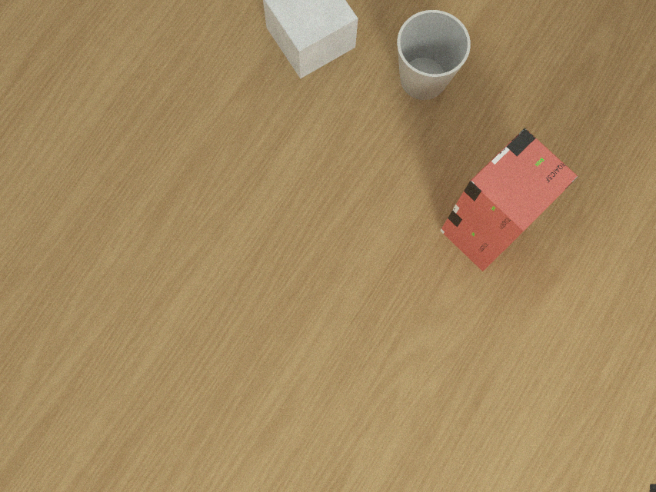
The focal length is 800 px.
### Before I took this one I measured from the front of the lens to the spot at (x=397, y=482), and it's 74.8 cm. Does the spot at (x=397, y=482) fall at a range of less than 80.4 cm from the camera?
Yes

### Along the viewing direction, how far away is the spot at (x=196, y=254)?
79.6 cm

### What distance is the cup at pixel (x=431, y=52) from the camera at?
83.3 cm

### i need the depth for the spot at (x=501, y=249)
70.5 cm

